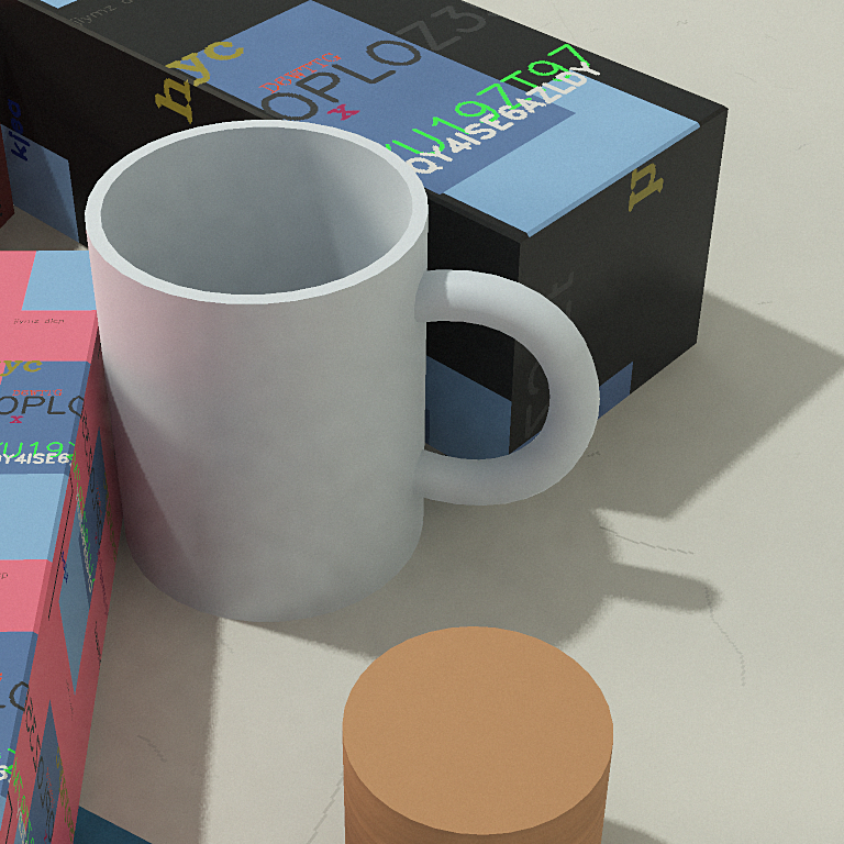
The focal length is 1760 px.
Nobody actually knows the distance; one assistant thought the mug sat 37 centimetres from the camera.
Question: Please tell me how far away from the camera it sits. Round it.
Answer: I'd say 33 centimetres.

